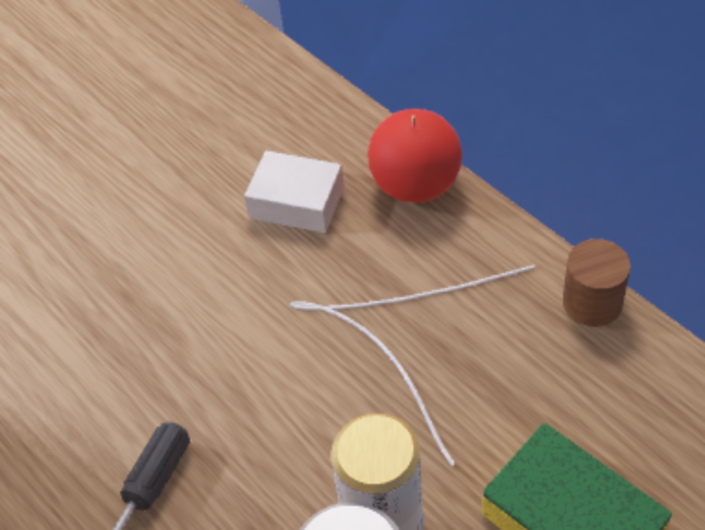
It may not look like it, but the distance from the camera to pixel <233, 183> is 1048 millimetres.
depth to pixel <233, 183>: 1048 millimetres
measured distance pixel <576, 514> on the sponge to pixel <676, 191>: 1624 millimetres
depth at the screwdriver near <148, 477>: 846 millimetres
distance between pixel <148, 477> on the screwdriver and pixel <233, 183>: 307 millimetres
